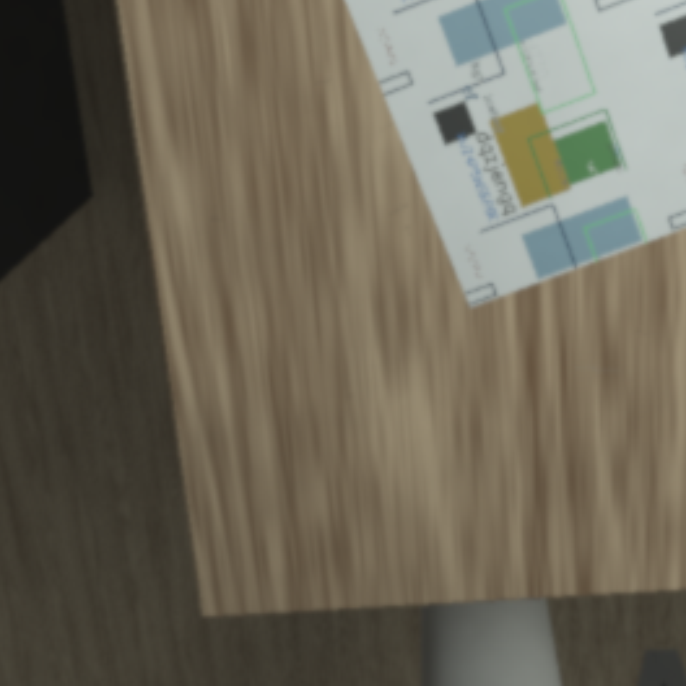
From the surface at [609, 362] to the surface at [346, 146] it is 13.8 cm.
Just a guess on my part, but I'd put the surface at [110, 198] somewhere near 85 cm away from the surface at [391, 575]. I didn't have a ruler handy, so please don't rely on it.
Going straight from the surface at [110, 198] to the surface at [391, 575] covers 90.4 cm.
